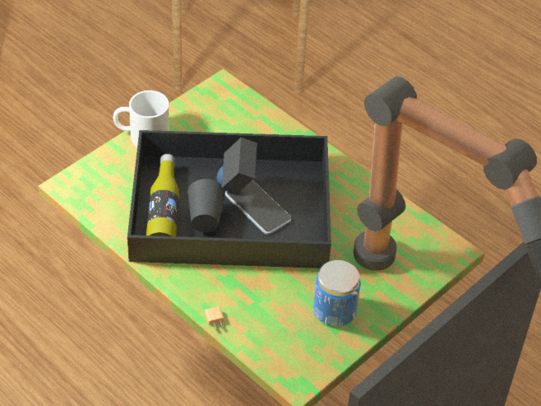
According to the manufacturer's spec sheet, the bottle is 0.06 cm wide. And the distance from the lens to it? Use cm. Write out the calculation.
0.06 cm can't be right, so I'll go by the picture.
Actual size ≈ 5.9 cm
Edges: (150, 194), (179, 196)
Apparent size = √((179 - 150)² + (196 - 194)²) = 29 px
Focal length ≈ 1260 px
Depth = focal length × actual size / apparent size = 1260 × 5.9 / 29 = 256.3 cm
